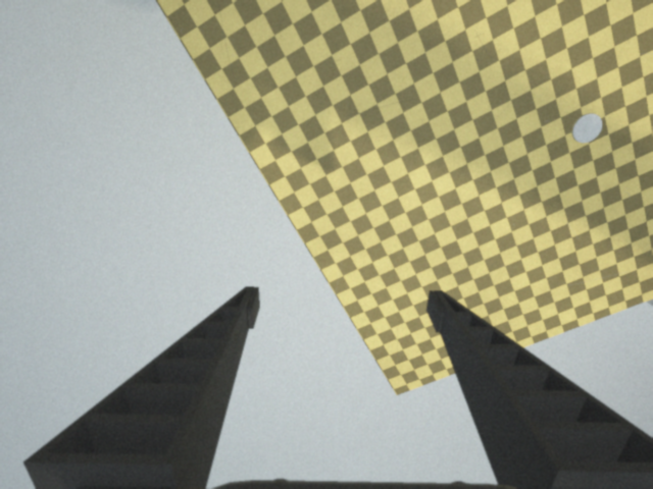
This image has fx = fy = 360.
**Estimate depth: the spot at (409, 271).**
Approximately 28.8 centimeters.

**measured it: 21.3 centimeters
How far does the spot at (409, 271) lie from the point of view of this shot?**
You said it's 21.3 centimeters.

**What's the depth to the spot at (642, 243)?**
That's 20.5 centimeters.

